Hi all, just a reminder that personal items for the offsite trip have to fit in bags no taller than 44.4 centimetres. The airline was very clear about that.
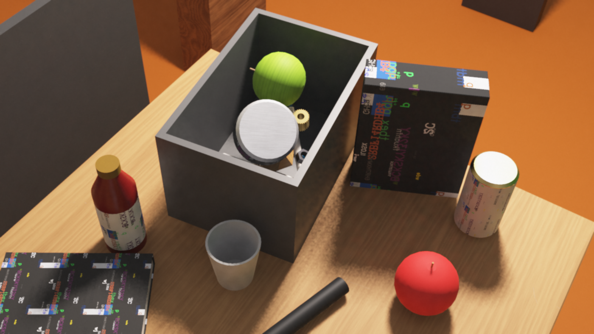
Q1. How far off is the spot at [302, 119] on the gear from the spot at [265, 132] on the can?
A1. ~10.4 centimetres.

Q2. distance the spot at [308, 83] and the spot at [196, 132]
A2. ~23 centimetres.

